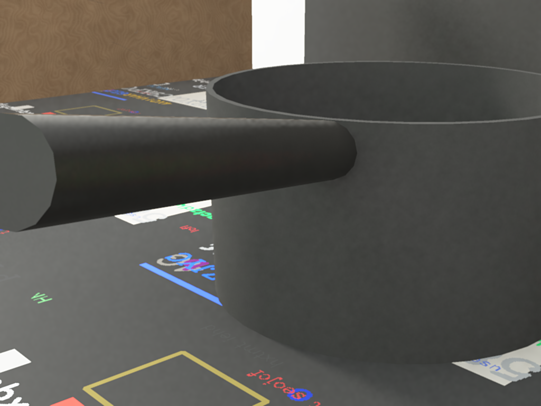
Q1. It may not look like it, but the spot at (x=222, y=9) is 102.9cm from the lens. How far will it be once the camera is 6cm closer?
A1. 96.9cm

